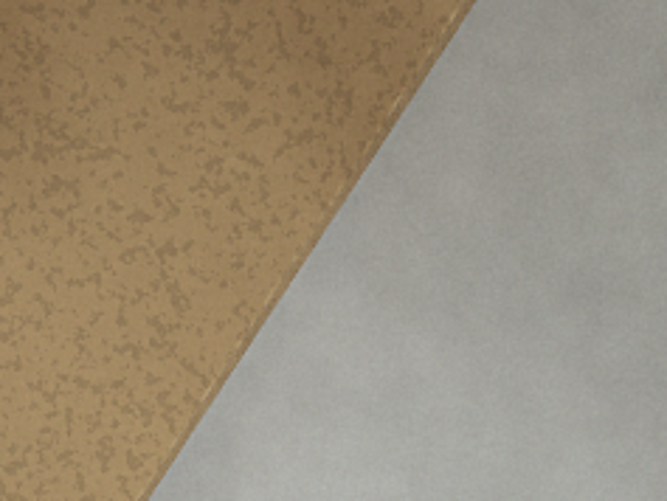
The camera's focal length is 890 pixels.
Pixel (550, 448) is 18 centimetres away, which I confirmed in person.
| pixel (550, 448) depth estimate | 18 centimetres |
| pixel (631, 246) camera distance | 17.6 centimetres |
